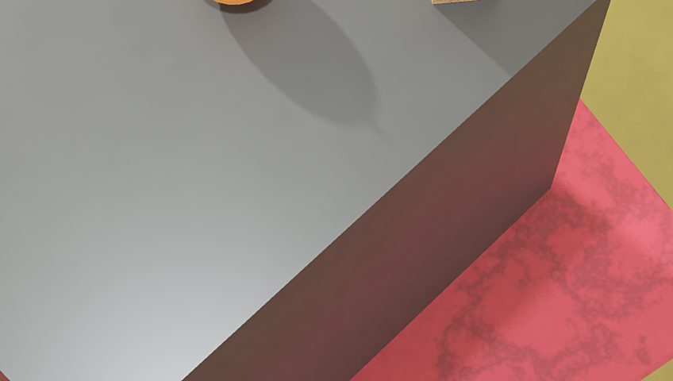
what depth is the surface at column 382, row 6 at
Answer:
1.134 m
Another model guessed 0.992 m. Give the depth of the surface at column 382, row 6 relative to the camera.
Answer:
1.134 m
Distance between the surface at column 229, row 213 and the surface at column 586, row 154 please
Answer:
0.525 m
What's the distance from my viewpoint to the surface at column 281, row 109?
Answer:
1.1 m
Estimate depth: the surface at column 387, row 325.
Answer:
1.364 m
